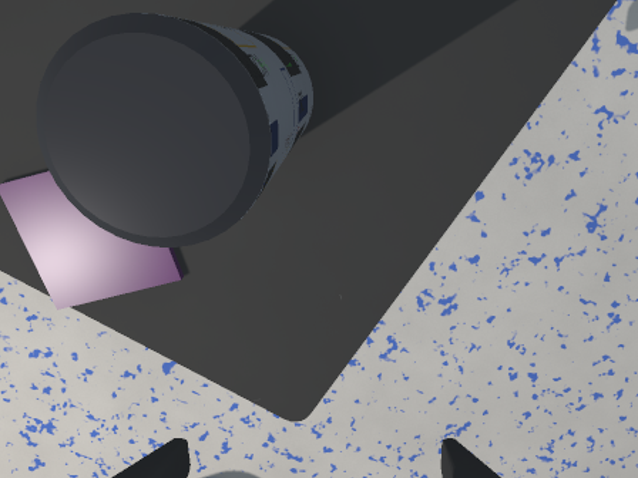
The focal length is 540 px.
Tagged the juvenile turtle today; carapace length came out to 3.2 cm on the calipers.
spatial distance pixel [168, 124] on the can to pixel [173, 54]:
1.5 cm
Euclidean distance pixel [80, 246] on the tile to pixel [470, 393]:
21.8 cm
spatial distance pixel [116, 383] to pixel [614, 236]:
27.6 cm
